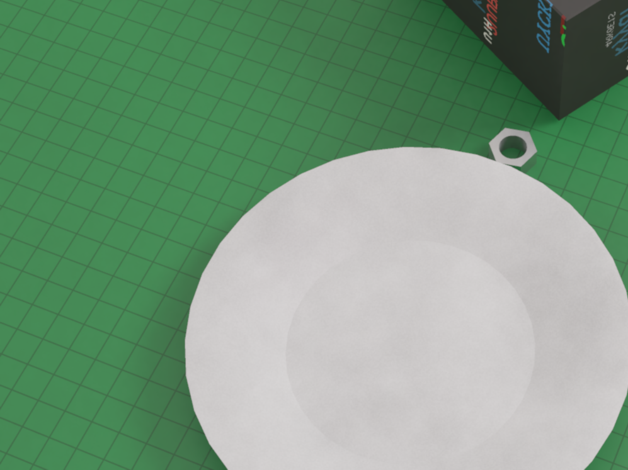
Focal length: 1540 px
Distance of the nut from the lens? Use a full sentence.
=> In camera coordinates, the nut has a depth of 70.4 cm.
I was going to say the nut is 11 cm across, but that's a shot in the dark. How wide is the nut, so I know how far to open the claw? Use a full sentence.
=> The width of the nut is 2.1 cm.
